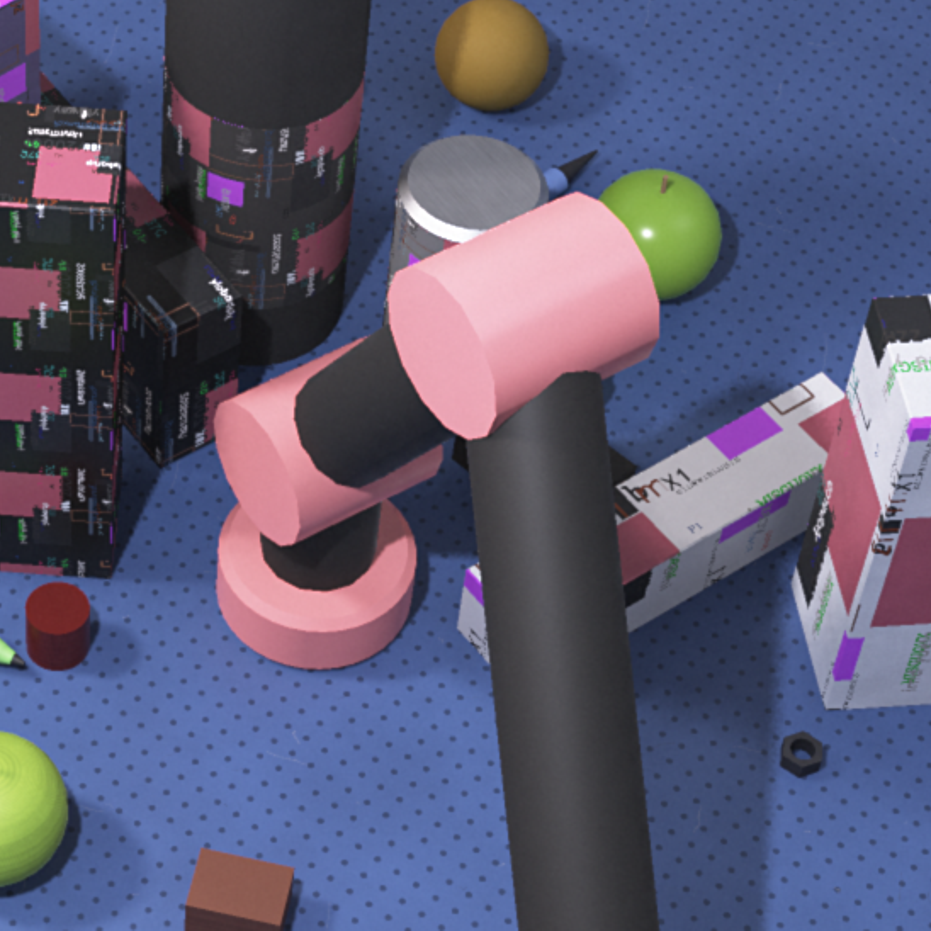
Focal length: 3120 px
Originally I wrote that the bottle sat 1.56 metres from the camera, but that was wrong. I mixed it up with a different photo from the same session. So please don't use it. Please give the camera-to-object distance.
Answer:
1.3 metres
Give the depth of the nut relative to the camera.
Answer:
1.31 metres
